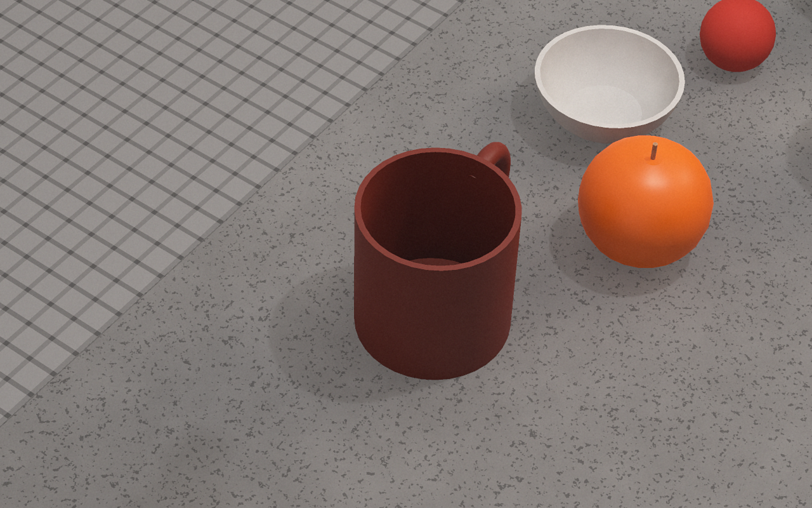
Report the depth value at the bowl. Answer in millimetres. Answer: 1050 mm
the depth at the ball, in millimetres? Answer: 1034 mm
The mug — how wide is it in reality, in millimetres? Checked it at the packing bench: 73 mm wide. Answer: 73 mm
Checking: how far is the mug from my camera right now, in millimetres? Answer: 890 mm
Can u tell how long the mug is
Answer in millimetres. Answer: 107 mm
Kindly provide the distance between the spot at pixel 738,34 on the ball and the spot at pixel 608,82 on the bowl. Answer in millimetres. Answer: 72 mm
